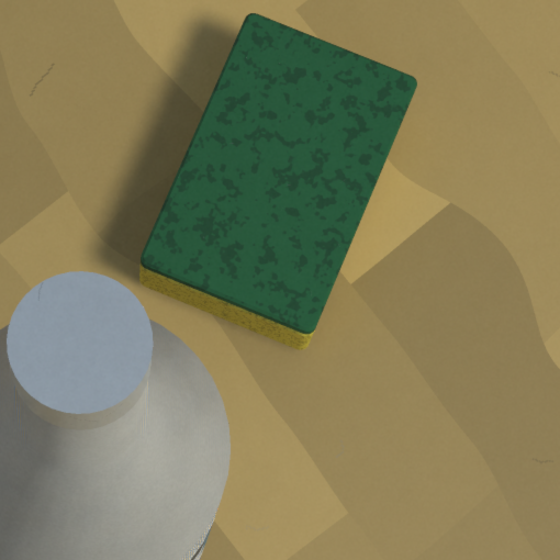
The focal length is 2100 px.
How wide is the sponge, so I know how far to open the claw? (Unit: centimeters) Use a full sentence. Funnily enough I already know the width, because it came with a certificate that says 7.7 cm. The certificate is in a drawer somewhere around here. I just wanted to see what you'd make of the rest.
The sponge has a width of 7.7 cm.

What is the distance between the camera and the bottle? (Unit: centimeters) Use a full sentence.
The range from the camera to the bottle is 57.9 cm.

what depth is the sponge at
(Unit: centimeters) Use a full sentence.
The z-distance from the camera to the sponge is 86.5 cm.

